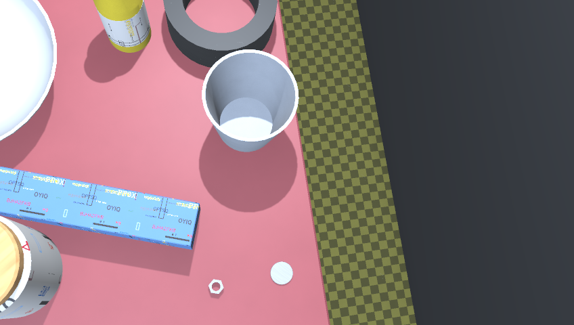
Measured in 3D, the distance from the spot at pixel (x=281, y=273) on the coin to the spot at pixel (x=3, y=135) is 287 mm.
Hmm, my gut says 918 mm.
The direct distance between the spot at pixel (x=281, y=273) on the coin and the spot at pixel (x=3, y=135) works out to 287 mm.
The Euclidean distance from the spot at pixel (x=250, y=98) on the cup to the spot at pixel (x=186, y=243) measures 168 mm.
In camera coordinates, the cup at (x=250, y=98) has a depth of 635 mm.
